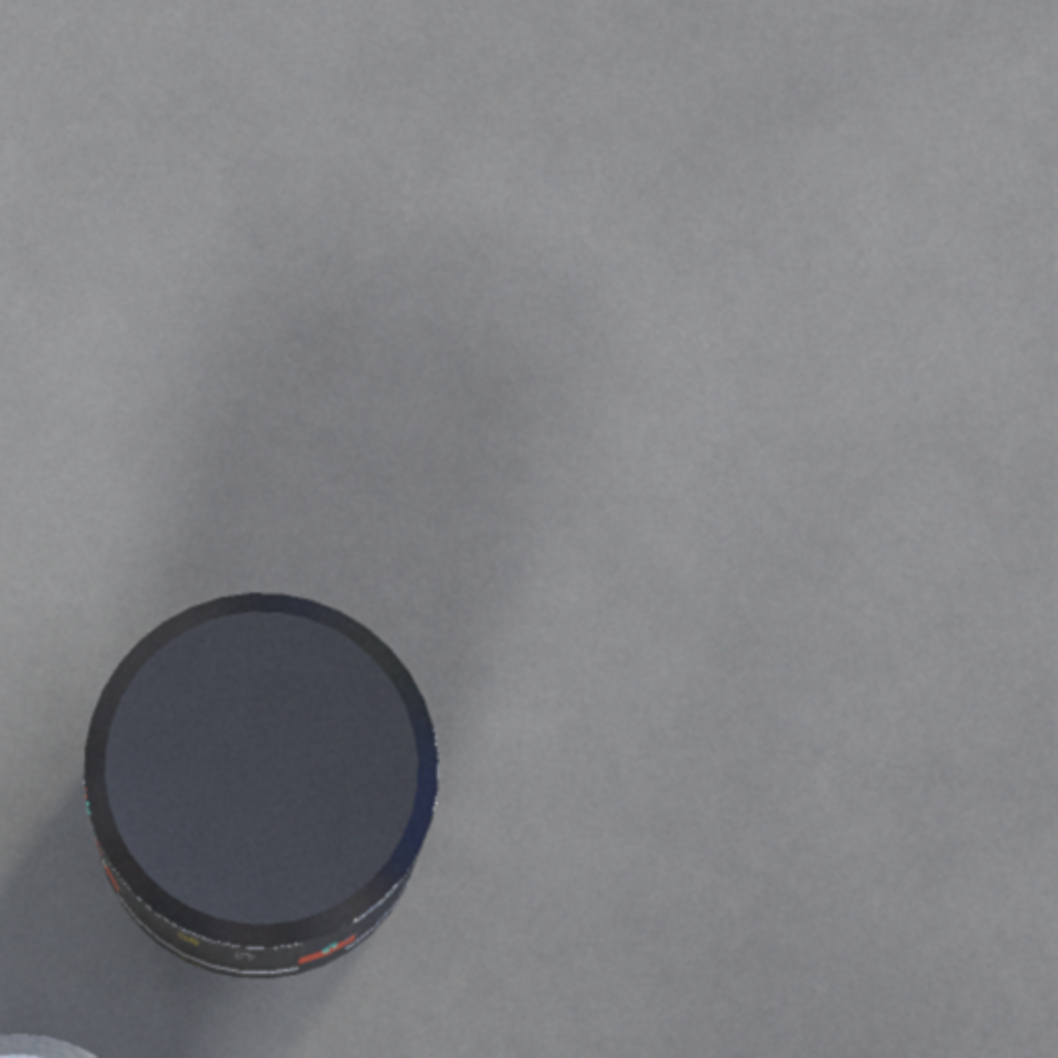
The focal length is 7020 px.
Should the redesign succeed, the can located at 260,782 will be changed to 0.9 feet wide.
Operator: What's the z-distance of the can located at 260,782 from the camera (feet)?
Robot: 4.3
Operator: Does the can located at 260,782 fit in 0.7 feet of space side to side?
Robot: yes
